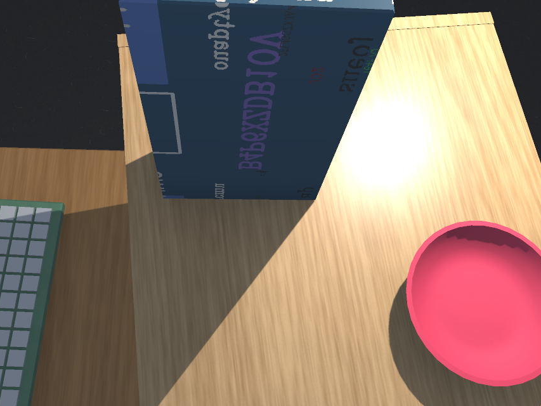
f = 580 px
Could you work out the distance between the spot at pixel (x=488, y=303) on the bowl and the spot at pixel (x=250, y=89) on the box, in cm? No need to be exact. about 20 cm
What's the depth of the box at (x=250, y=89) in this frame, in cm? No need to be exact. about 24 cm
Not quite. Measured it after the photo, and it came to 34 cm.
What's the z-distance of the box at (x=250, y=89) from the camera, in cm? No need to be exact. 34 cm
